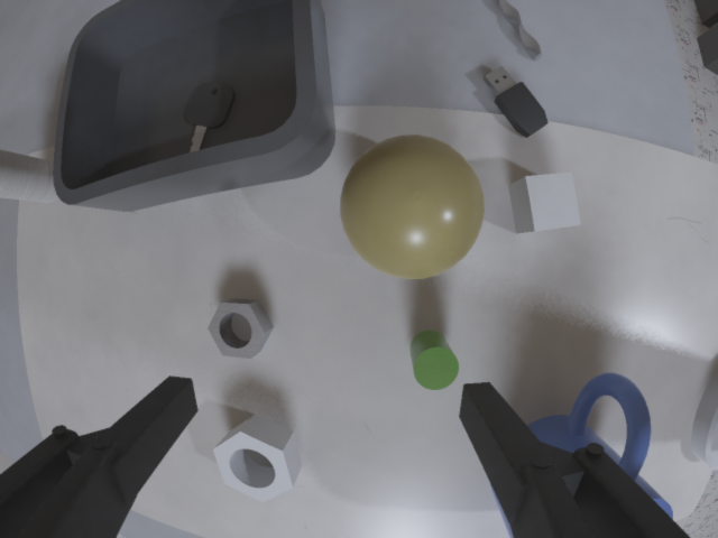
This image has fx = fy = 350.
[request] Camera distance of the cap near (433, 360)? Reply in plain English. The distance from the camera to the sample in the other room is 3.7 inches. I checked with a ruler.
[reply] Its depth is about 5.1 inches.
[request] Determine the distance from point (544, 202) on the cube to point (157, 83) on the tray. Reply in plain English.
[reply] Looks like 8.3 inches.
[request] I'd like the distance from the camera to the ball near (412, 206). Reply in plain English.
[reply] About 4.1 inches.
